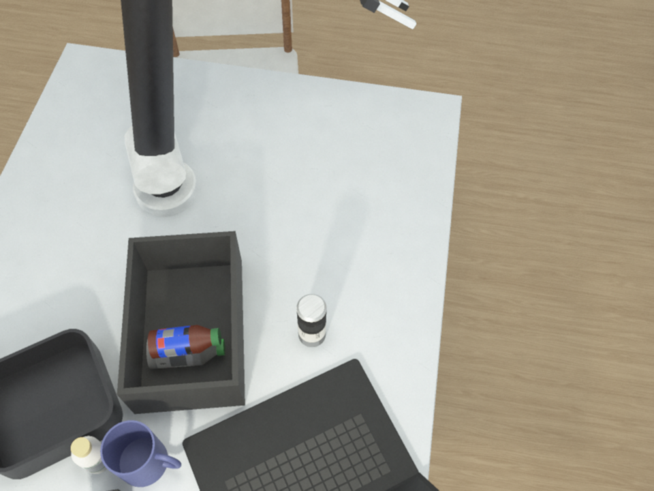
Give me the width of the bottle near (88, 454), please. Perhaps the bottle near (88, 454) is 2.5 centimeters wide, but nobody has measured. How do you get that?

Distance ≈ 107.7 cm
Endpoints: (73, 459), (99, 453)
Apparent size = √((99 - 73)² + (459 - 453)²) = 27 px
Focal length ≈ 660 px
Actual size = distance · apparent size / focal length = 107.7 · 27 / 660 = 4.4 cm
